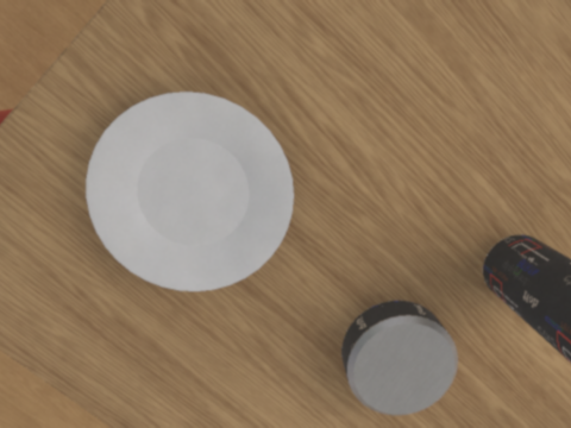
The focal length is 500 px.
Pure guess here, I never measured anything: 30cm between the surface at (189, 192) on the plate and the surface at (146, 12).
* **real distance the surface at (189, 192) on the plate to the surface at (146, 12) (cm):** 12
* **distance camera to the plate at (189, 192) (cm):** 36
